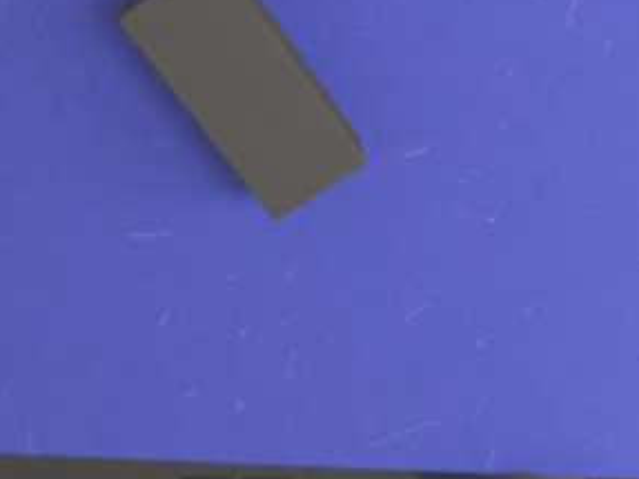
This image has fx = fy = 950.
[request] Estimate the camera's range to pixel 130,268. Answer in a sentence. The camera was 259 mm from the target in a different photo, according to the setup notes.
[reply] In camera coordinates, pixel 130,268 has a depth of 426 mm.
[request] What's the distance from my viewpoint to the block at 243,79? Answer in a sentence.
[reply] In camera coordinates, the block at 243,79 has a depth of 356 mm.
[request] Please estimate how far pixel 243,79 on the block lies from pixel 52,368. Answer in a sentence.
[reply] Going straight from pixel 243,79 on the block to pixel 52,368 covers 182 mm.
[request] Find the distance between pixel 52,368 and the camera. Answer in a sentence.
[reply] Pixel 52,368 has a depth from the camera of 449 mm.
